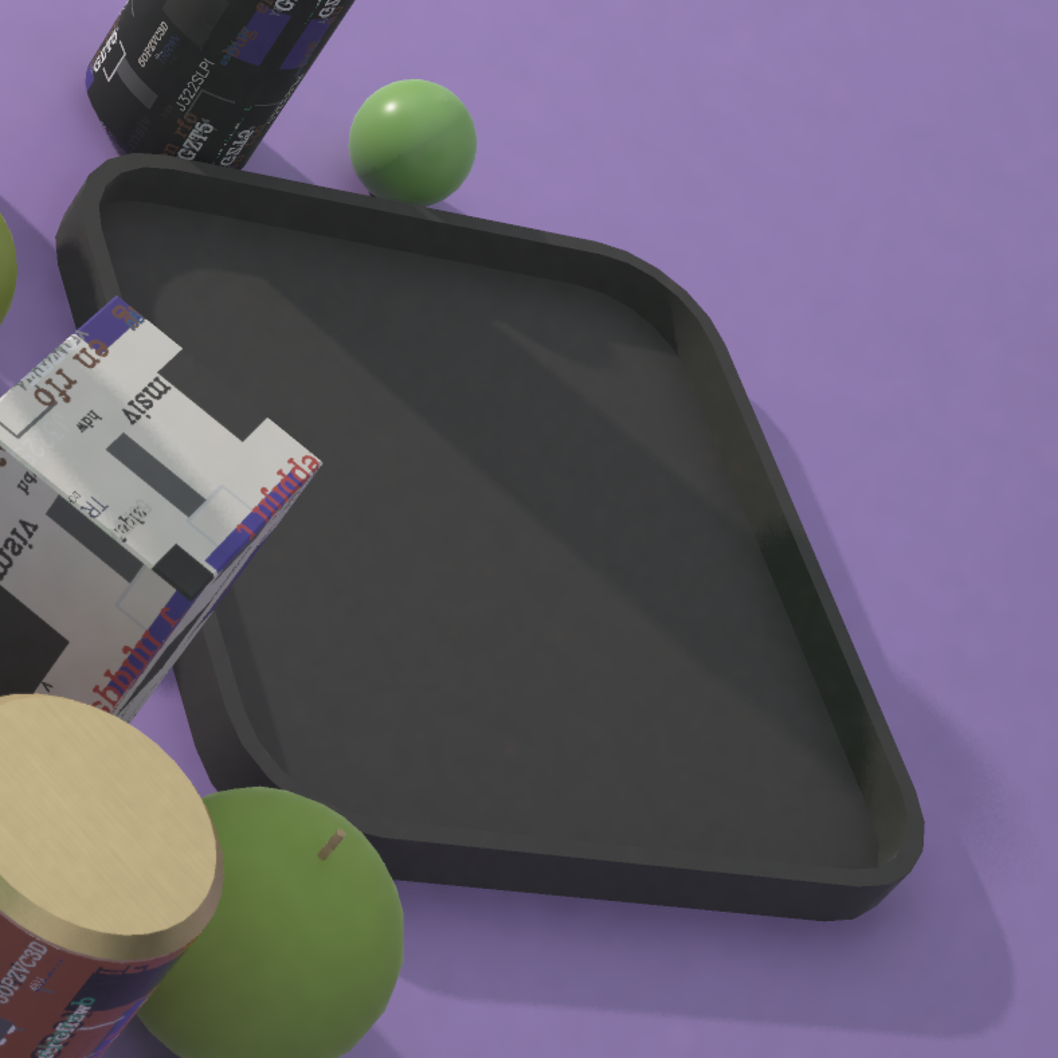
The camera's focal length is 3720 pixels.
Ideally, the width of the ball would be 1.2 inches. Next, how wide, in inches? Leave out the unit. 1.7
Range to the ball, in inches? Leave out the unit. 48.1
